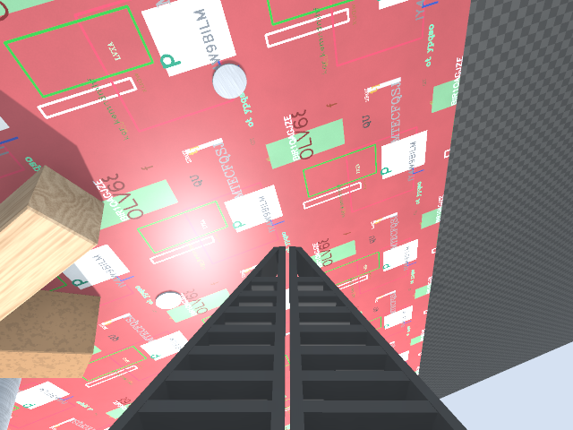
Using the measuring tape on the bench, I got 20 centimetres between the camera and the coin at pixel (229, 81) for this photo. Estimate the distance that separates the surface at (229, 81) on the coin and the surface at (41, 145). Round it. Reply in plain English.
Between the surface at (229, 81) on the coin and the surface at (41, 145), the distance is 11 centimetres.
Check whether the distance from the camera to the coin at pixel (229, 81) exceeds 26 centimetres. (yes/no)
no
